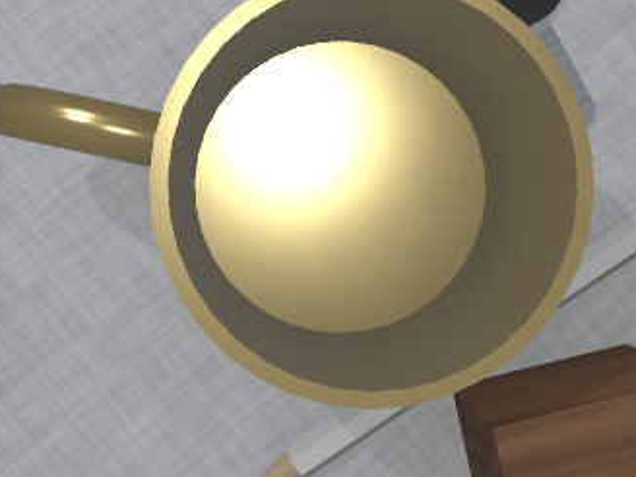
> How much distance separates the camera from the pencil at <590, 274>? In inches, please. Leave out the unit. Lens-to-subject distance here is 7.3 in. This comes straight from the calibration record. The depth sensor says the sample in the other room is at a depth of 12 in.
7.3
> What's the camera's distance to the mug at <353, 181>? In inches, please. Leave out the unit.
7.3
